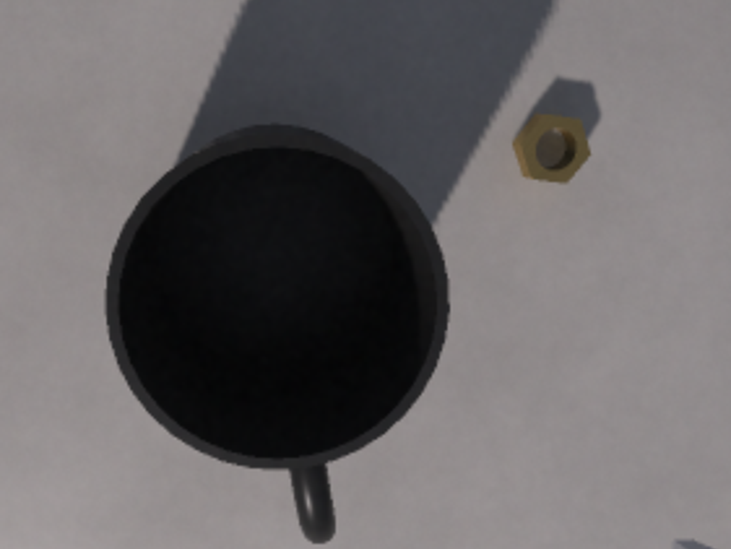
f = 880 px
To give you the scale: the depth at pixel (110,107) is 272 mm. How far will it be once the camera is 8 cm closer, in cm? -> 19.2 cm
